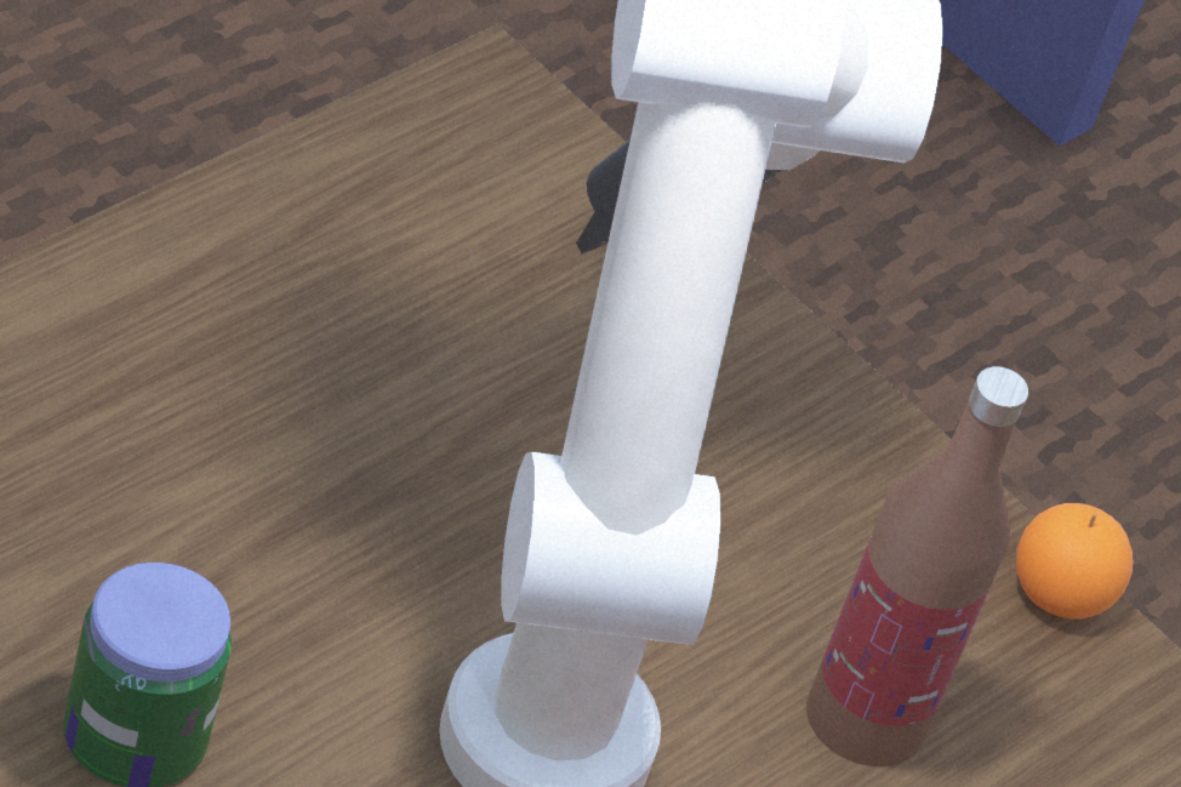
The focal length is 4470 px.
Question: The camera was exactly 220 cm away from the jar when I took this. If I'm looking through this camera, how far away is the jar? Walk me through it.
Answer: Distance = 220.0 cm (as stated)
Answer: 220.0 cm
